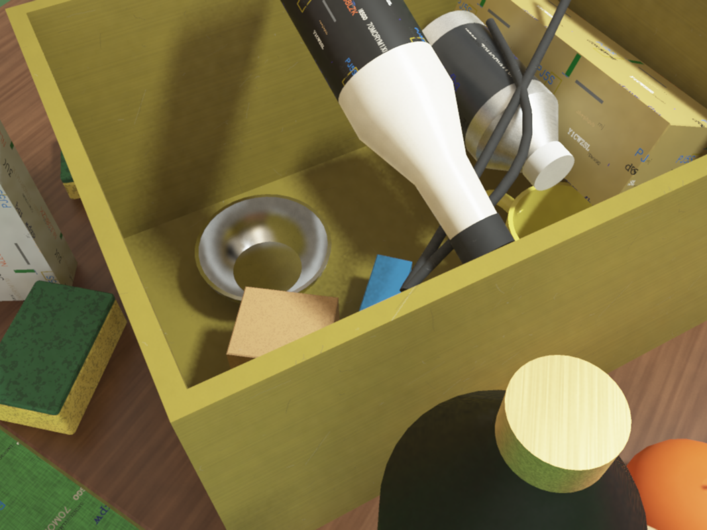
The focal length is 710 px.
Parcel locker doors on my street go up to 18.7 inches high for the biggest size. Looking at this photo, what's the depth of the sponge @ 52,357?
19.3 inches

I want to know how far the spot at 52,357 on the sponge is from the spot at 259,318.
5.9 inches

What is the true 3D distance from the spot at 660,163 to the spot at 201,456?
12.9 inches

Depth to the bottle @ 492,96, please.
17.7 inches

